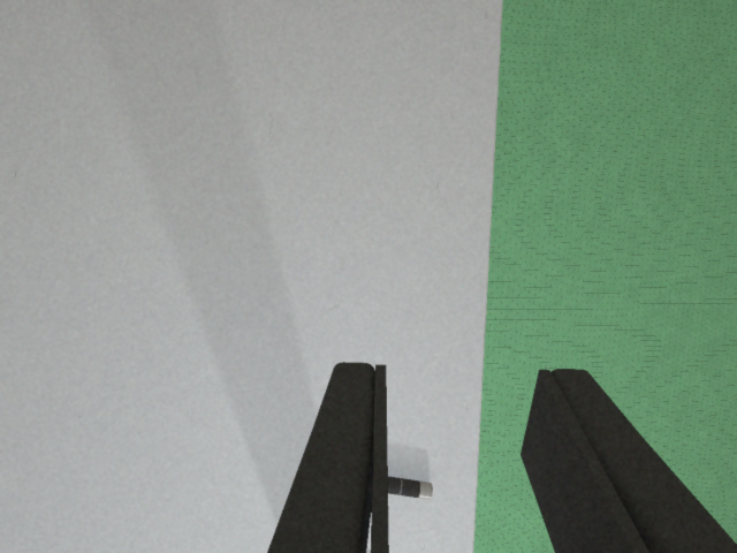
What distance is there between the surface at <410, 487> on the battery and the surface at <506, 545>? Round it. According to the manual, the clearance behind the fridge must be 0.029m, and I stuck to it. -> ~1.14m.
